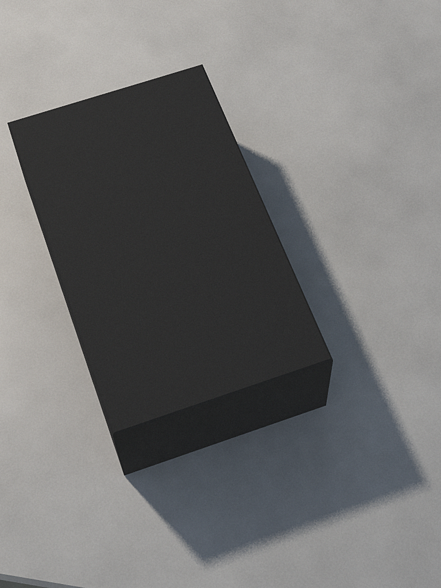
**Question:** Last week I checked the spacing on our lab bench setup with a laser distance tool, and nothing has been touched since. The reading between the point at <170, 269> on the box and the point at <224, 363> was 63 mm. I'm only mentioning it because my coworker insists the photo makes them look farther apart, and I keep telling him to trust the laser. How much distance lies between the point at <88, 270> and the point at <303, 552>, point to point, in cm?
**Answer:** 19

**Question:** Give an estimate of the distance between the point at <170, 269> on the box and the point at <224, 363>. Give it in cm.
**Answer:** 6.3

